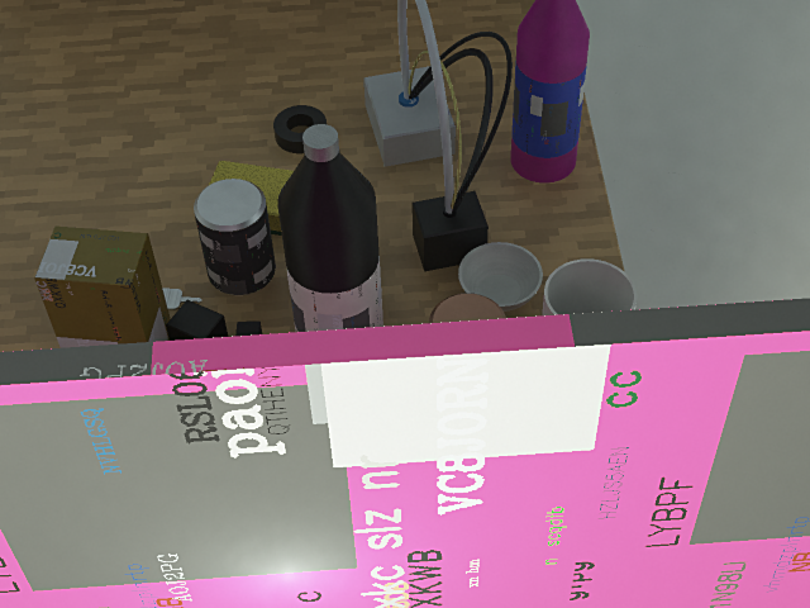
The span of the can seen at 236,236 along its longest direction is 0.4 ft.
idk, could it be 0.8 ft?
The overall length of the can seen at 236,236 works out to 0.4 ft.
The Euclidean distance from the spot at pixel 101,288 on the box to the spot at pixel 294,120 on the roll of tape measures 1.4 ft.
